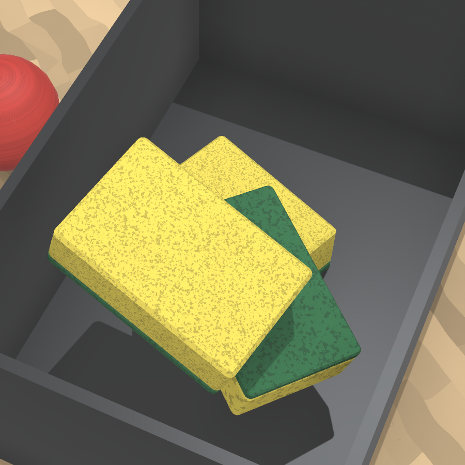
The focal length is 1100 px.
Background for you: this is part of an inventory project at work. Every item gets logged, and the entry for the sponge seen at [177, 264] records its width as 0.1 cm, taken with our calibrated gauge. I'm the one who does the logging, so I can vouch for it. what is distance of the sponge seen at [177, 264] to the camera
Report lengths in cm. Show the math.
0.1 cm can't be right, so I'll go by the picture.
Actual size ≈ 10.3 cm
Opposite edges: (88, 193), (265, 335)
Apparent size = √((265 - 88)² + (335 - 193)²) = 227 px
Depth = focal length × actual size / apparent size = 1100 × 10.3 / 227 = 49.9 cm
